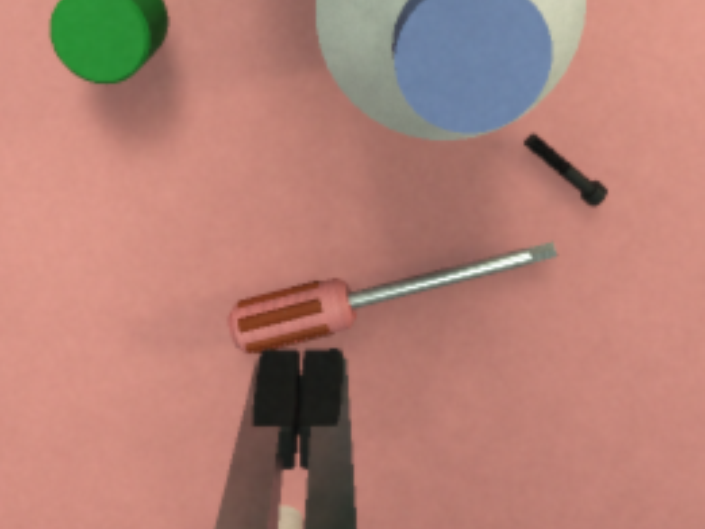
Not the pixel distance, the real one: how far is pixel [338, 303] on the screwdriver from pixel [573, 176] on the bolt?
Straight line: 10.2 cm.
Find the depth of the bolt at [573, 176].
Roughly 31.1 cm from the viewpoint.
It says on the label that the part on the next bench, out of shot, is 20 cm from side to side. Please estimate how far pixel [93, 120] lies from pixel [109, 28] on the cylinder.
Just about 5.7 cm.
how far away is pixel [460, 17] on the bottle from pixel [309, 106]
16 cm or so.
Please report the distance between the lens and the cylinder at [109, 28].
The cylinder at [109, 28] sits about 26.1 cm away.
